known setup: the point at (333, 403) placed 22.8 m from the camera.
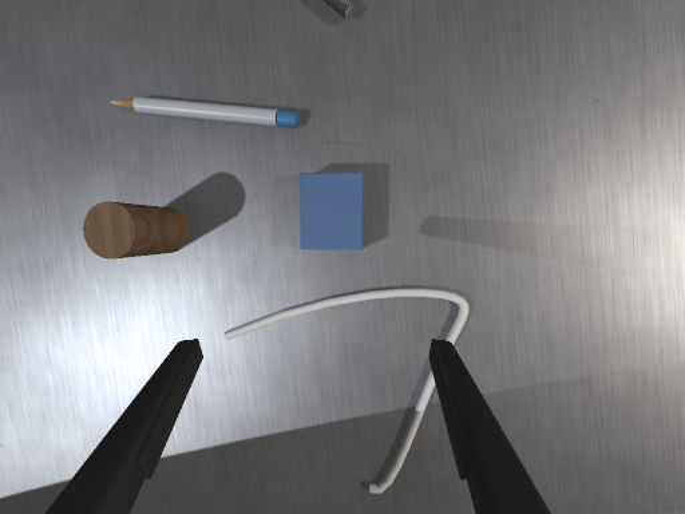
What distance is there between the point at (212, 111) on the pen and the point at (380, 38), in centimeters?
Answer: 10.9 cm
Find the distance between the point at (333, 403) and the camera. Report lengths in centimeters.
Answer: I think there's been a mix-up: it looks like 22.8 cm, not 22.8 m.
